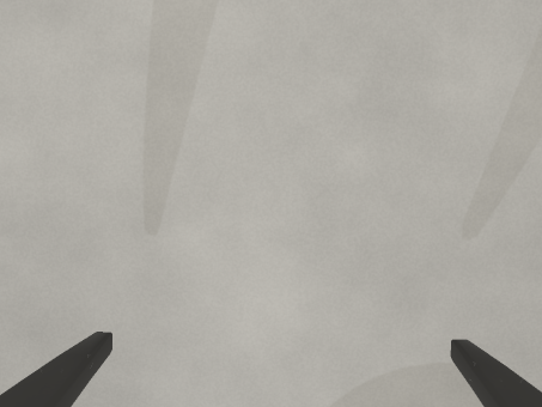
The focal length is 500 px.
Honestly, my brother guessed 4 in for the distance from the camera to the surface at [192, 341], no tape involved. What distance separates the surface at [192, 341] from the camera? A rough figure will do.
6 in
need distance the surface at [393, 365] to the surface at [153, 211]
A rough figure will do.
3 in
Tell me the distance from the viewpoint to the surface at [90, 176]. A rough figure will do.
6 in
